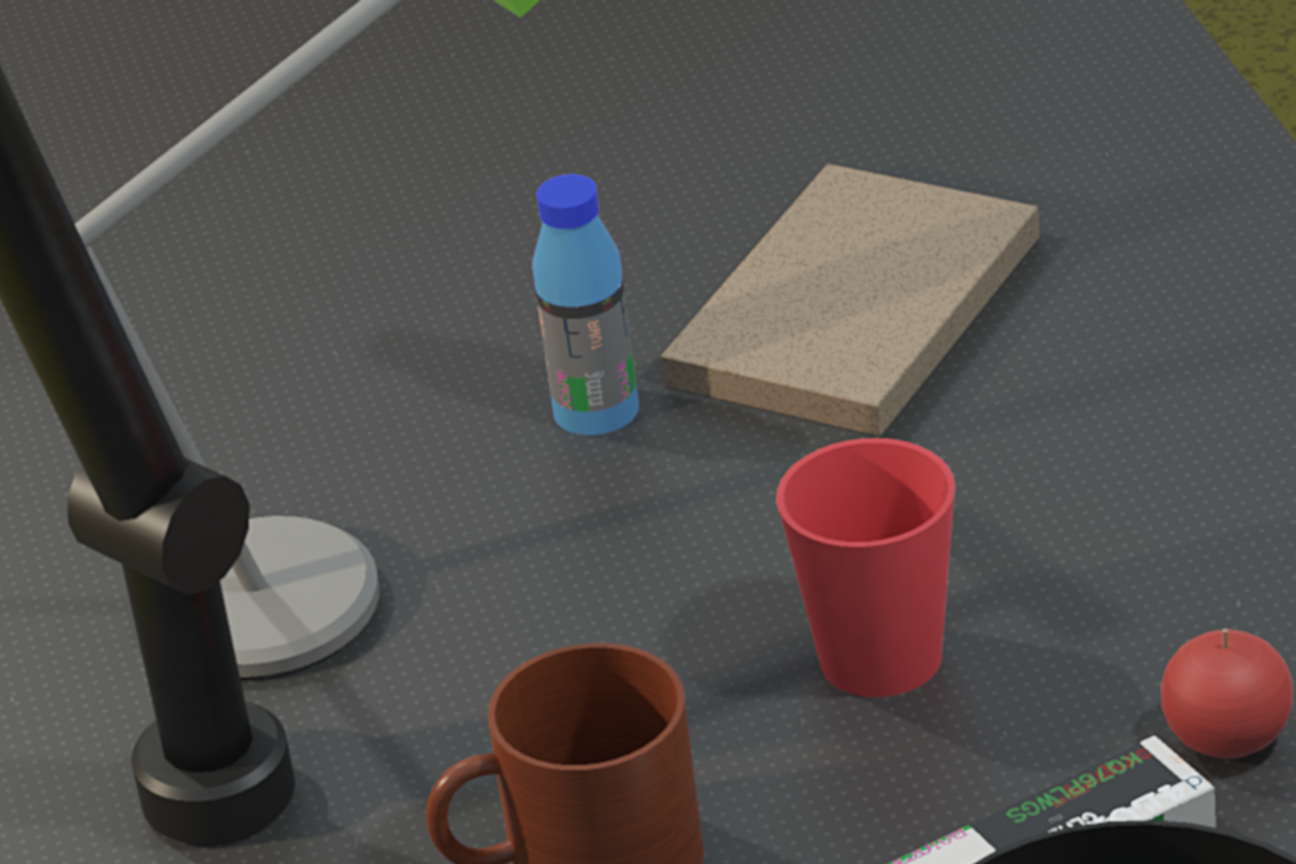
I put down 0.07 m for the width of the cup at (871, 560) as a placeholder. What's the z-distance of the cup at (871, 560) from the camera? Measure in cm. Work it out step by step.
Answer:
Actual size ≈ 7.1 cm
Edges: (795, 568), (947, 568)
Apparent size = 947 − 795 = 152 px
Focal length ≈ 4580 px
Depth = focal length × actual size / apparent size = 4580 × 7.1 / 152 = 213.9 cm
